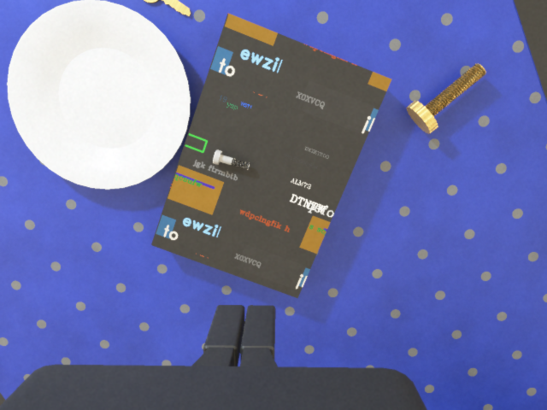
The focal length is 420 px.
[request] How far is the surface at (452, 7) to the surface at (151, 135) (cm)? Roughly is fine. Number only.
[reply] 27
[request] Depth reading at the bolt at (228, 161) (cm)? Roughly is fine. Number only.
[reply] 33
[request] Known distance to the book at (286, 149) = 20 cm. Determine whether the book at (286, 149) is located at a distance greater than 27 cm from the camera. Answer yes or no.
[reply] No
